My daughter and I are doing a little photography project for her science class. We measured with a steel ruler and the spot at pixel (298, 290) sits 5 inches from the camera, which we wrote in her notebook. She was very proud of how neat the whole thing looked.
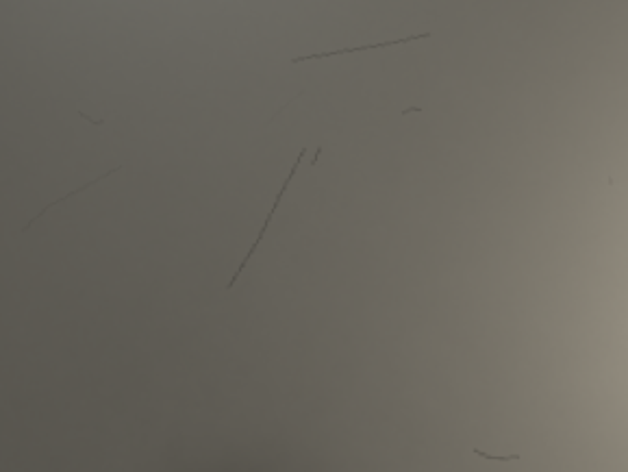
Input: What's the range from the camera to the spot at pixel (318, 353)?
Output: Depth: 4.9 inches.
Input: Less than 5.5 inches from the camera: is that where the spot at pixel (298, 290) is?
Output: yep
